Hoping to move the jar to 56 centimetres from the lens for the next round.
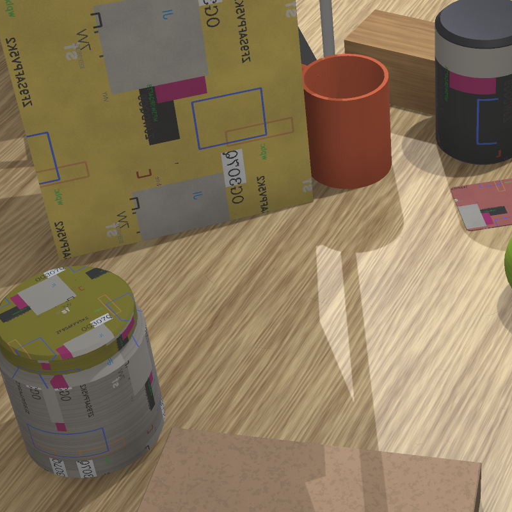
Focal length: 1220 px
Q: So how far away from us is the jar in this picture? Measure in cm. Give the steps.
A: Real span ~ 12.3 cm
Edges: (47, 270), (114, 471)
Span in the image = sqrt((114 - 47)**2 + (471 - 270)**2) = 212 px
Depth = focal length * real span / span in the image = 1220 * 12.3 / 212 = 70.8 cm
